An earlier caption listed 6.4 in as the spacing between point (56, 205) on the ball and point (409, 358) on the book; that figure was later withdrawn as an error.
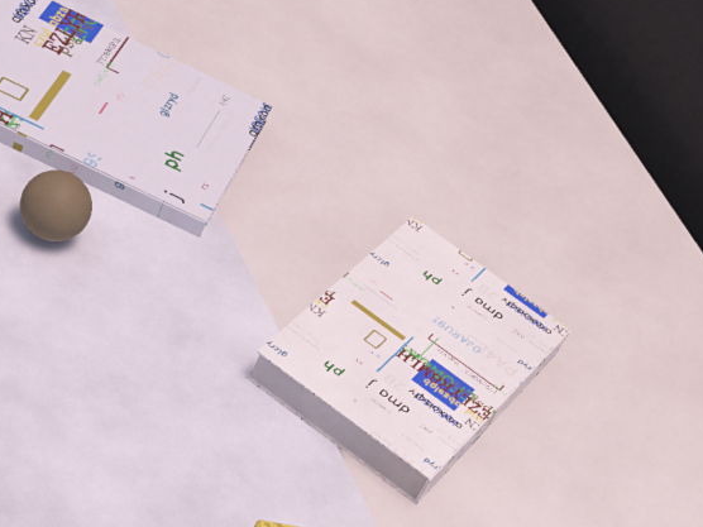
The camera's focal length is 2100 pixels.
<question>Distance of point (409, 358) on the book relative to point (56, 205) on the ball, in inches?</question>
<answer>8.4</answer>
